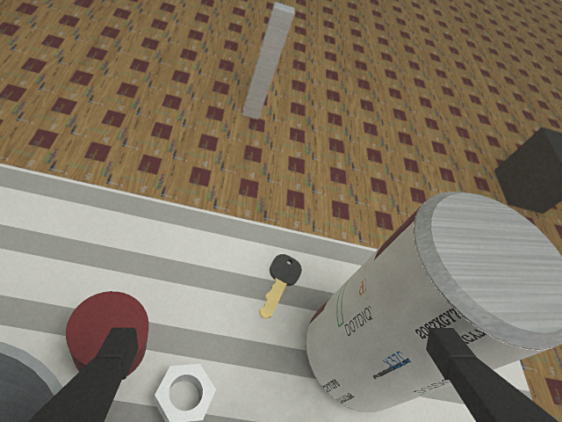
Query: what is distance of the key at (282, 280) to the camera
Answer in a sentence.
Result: Along the camera's viewing axis, the key at (282, 280) is 25.3 cm out.
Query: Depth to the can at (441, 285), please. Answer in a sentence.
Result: The can at (441, 285) sits 13.7 cm from the camera.
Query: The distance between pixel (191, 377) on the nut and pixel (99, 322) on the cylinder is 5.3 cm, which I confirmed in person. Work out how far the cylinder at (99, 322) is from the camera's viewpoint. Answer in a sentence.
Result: The camera sees the cylinder at (99, 322) at a depth of 17.6 cm.
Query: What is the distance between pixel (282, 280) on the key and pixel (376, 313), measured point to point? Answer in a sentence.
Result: Measured point to point, pixel (282, 280) on the key and pixel (376, 313) are 9.3 cm apart.
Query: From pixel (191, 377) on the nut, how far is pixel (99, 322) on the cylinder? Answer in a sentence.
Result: Pixel (191, 377) on the nut and pixel (99, 322) on the cylinder are 5.3 cm apart.
